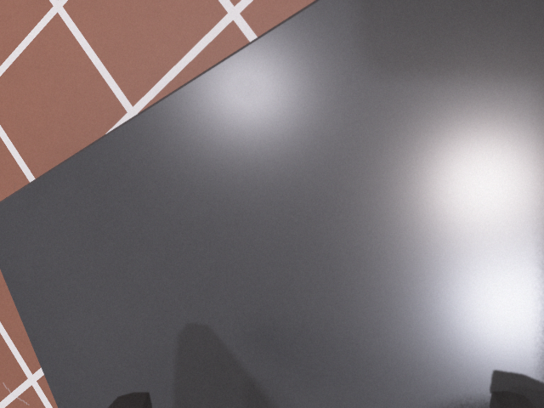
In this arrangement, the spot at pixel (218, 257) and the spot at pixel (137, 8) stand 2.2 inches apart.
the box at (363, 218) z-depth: 3.6 inches
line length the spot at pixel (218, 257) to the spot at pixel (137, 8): 2.2 inches
